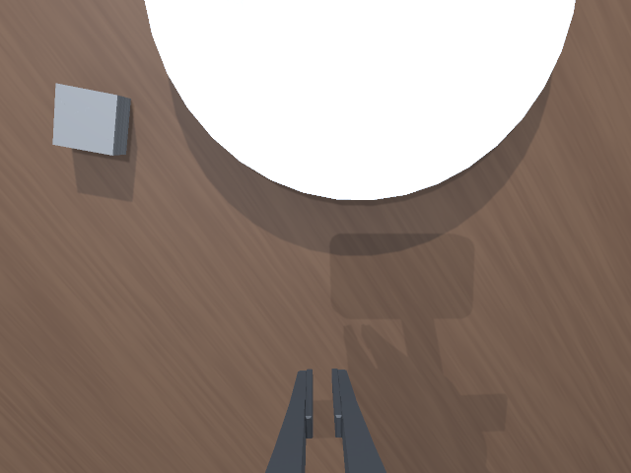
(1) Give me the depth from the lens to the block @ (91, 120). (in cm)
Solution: 21.8 cm.
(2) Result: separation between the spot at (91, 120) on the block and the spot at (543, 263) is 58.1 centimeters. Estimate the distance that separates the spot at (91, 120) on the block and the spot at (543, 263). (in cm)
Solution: 58.1 cm.
